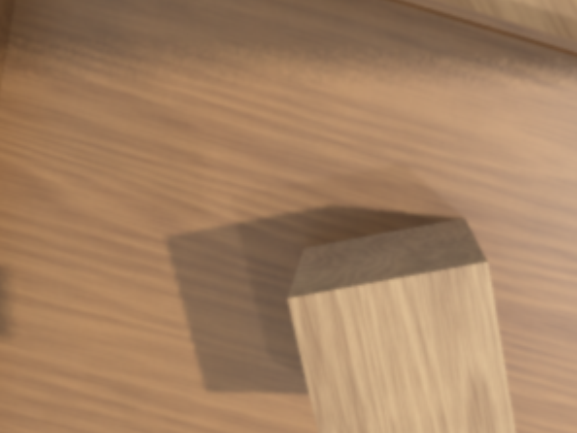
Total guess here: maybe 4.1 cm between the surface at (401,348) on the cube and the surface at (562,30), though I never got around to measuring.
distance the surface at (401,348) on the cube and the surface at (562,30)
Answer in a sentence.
A straight line from the surface at (401,348) on the cube to the surface at (562,30) would be 10.6 cm long.
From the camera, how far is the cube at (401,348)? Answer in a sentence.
Along the camera's viewing axis, the cube at (401,348) is 19.8 cm out.
